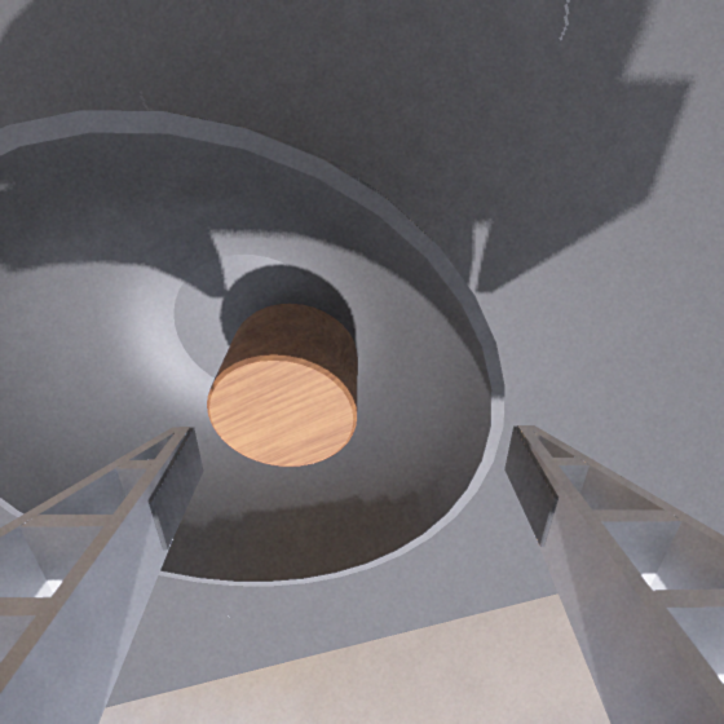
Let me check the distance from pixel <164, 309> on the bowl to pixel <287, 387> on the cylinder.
I'd say 5.7 centimetres.
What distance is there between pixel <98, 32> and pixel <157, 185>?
I'd say 3.9 centimetres.
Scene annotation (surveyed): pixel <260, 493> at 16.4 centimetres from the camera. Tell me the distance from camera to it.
From what you told me, 16.4 centimetres.
